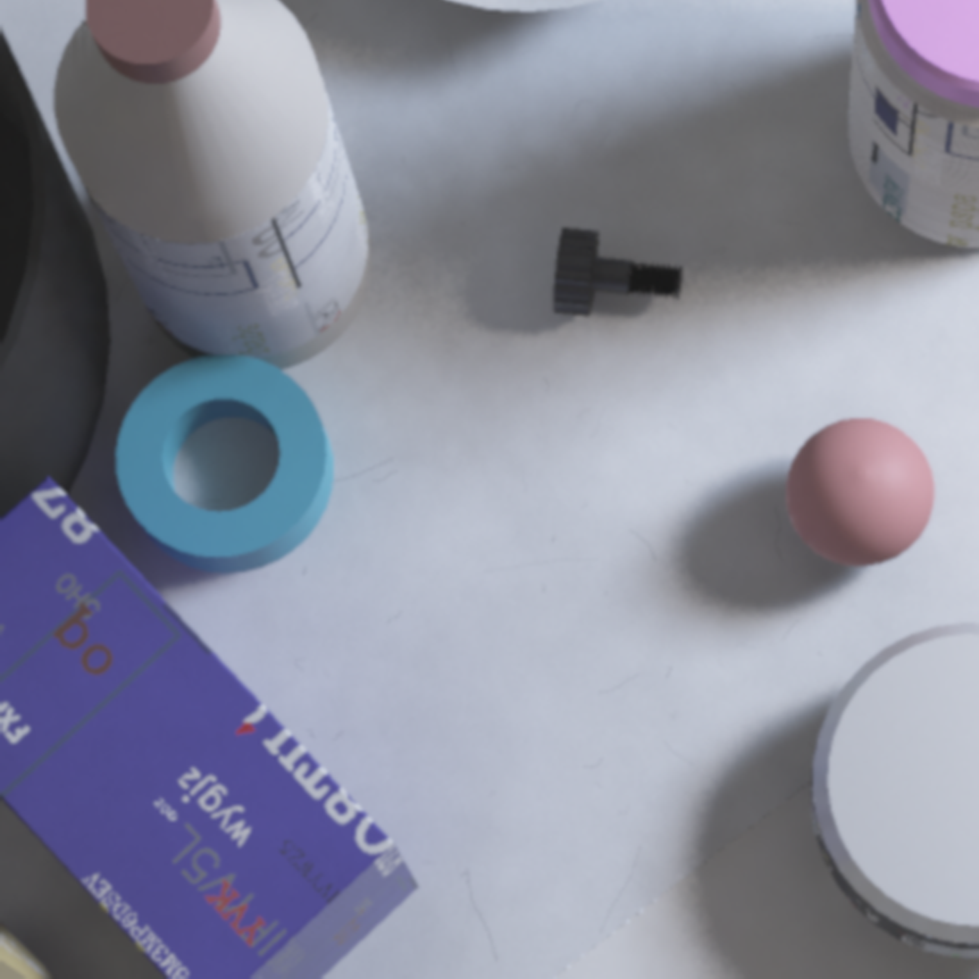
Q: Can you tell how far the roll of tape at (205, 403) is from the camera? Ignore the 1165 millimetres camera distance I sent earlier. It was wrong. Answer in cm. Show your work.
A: Actual span ≈ 5.6 cm
Edge pixels: (133, 510), (320, 416)
Span in the image = √((320 - 133)² + (510 - 416)²) = 209 px
Focal length ≈ 3750 px
Depth = focal length · actual span / span in the image = 3750 · 5.6 / 209 = 100.5 cm
